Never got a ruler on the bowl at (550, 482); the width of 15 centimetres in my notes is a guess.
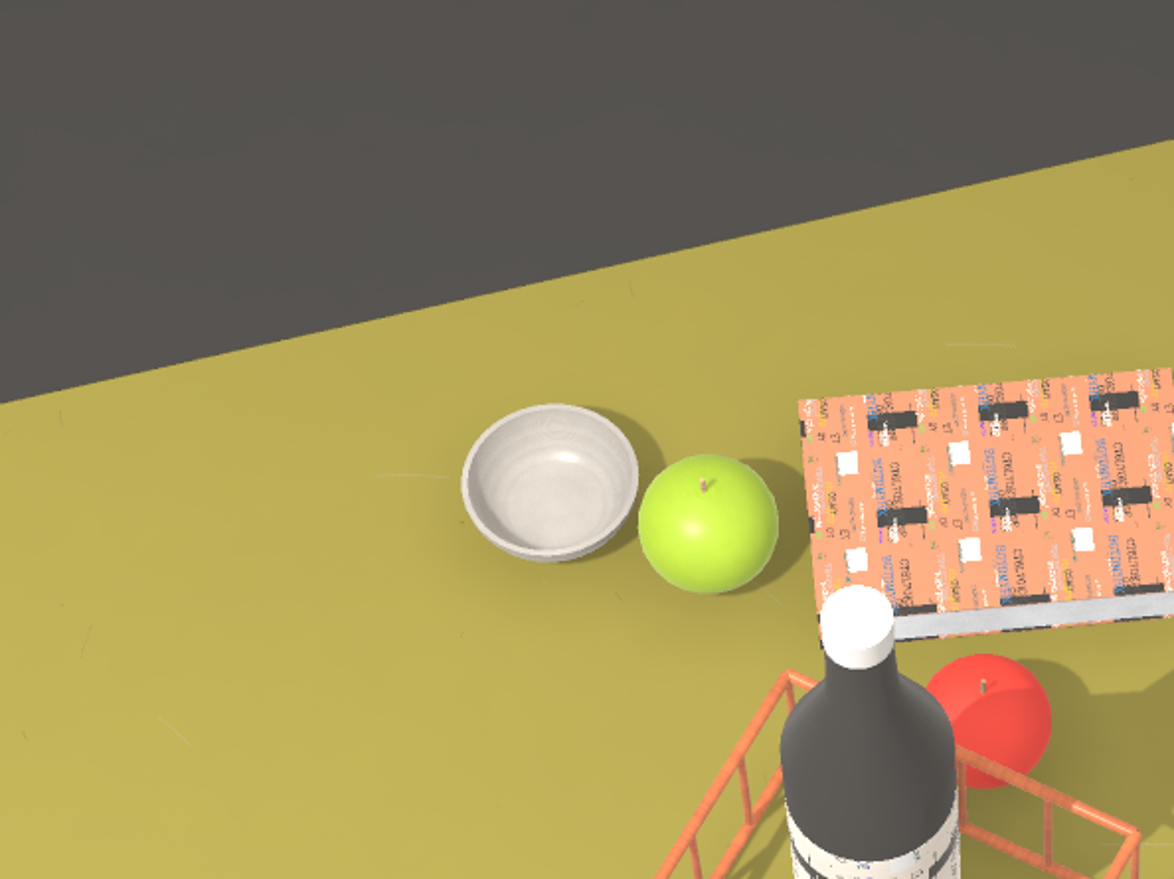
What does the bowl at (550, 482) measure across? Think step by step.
Depth ≈ 218.3 cm
Edge pixels: (461, 483), (637, 483)
Apparent size = 637 − 461 = 176 px
Focal length ≈ 4440 px
Real size = depth × apparent size ÷ focal length = 218.3 × 176 ÷ 4440 = 8.7 cm
